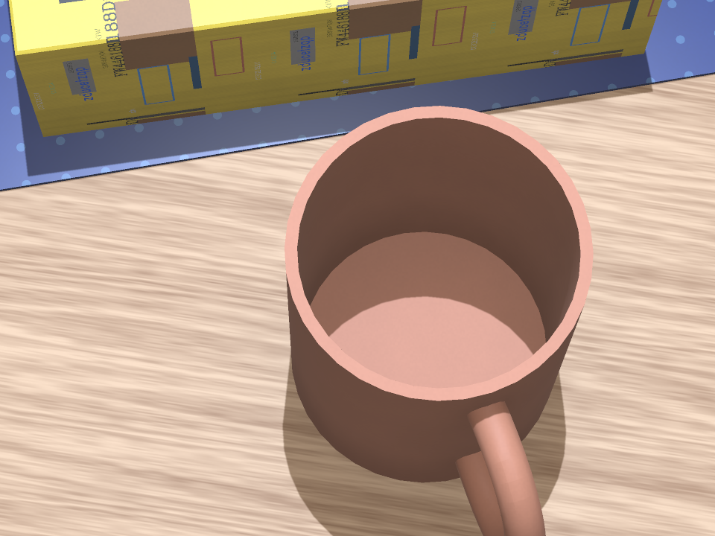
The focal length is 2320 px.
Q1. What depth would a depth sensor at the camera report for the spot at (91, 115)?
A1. 64.3 cm

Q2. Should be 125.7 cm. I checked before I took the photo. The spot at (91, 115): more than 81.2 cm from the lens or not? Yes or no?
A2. yes

